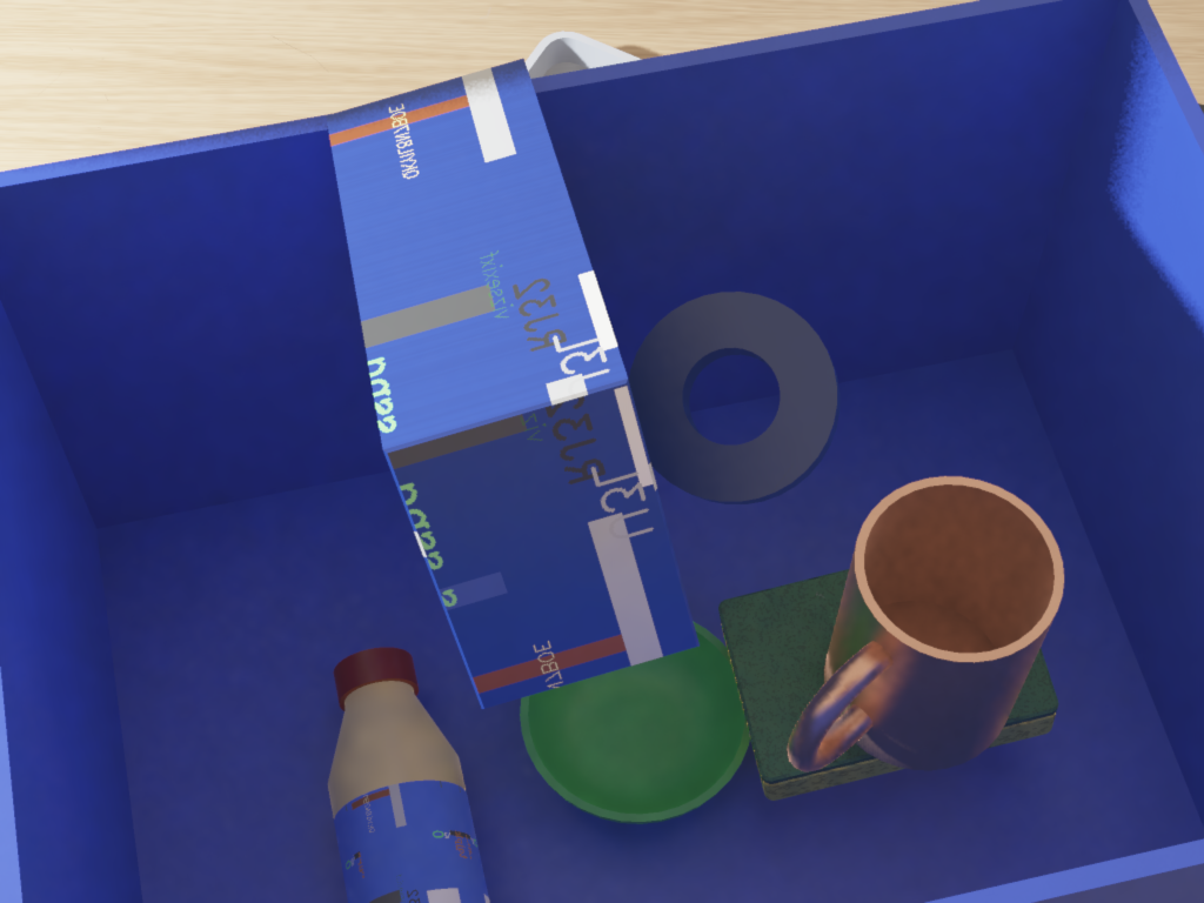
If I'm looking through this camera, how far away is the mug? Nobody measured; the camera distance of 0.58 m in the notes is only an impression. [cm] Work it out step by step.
Physical size ≈ 6.3 cm
Endpoints: (840, 608), (1028, 672)
Size in pixels = √((1028 - 840)² + (672 - 608)²) = 199 px
Focal length ≈ 2100 px
Distance from the camera = focal length · physical size / size in pixels = 2100 · 6.3 / 199 = 66.5 cm
